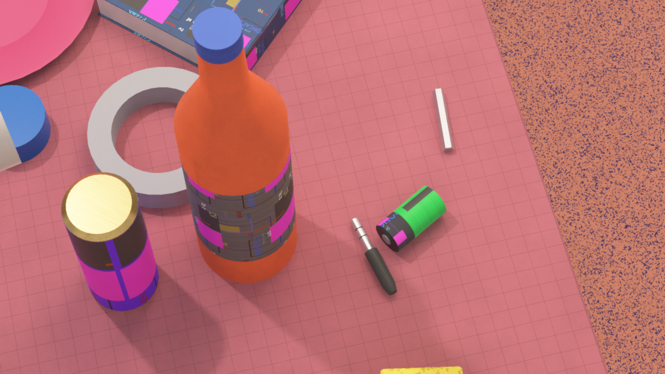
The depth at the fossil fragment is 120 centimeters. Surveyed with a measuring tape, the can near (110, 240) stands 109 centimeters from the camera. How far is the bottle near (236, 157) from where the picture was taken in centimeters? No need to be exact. 104 centimeters from the camera.
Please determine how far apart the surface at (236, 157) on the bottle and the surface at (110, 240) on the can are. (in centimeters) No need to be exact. Straight line: 12 centimeters.
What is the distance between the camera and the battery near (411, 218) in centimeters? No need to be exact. The camera is 121 centimeters from the battery near (411, 218).
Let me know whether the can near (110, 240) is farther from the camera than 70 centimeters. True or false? True.
